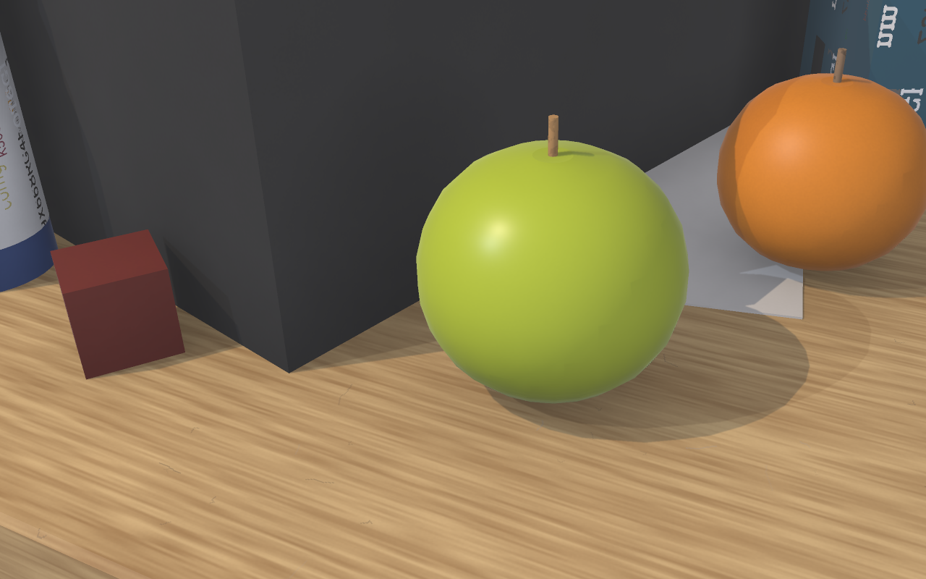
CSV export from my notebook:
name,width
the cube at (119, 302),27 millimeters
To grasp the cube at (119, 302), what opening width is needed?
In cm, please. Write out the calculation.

Actual size ≈ 2.7 cm (from the question)
There's nothing to calculate: the width is 2.7 cm.
